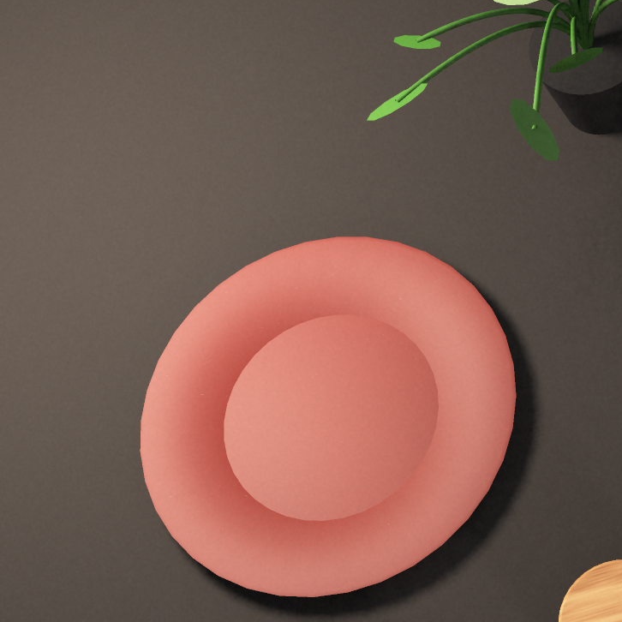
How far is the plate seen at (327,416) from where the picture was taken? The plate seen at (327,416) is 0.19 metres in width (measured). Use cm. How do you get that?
Physical span ~ 19.0 cm (from the question)
Edge pixels: (189, 554), (466, 278)
Span in pixels = sqrt((466 - 189)**2 + (554 - 278)**2) = 391 px
Focal length ~ 1820 px
Depth = focal length * physical span / span in pixels = 1820 * 19.0 / 391 = 88.4 cm
